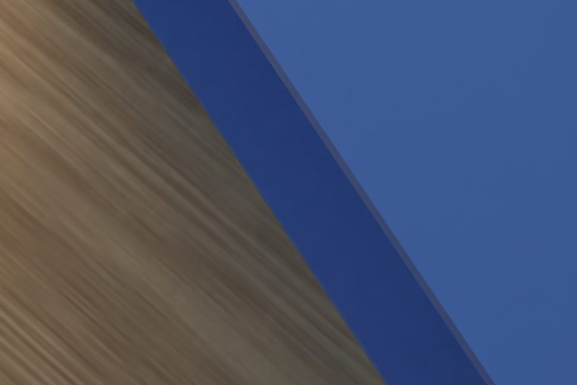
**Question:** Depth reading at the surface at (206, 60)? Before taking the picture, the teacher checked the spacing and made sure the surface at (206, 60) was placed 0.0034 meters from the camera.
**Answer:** It looks closer to 0.764 meters, so I'd double-check that 0.0034 meters.

